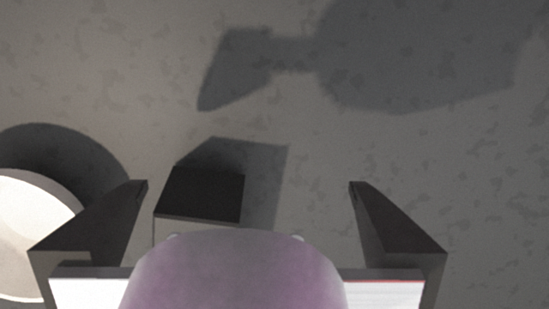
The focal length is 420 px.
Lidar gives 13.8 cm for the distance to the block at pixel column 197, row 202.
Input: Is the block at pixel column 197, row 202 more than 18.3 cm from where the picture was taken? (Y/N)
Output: N.
